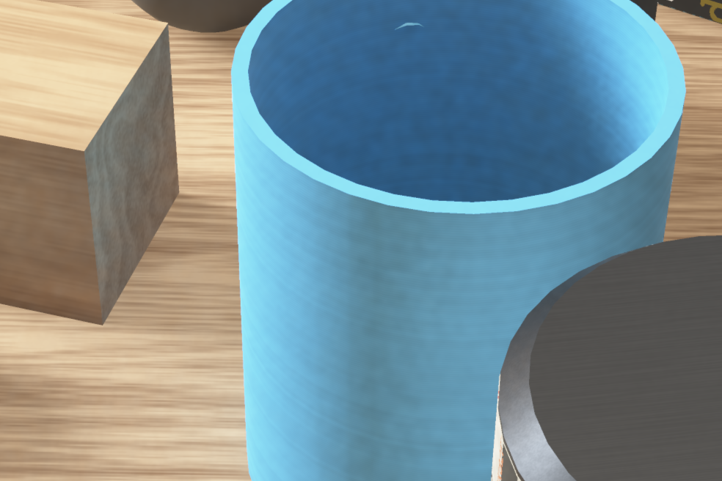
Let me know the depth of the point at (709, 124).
49.1 cm.
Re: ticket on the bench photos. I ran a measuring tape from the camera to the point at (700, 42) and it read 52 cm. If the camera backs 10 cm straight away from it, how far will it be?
62 cm.
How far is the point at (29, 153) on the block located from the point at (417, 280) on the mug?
11.9 cm.
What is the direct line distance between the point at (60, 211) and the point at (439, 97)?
8.8 cm.
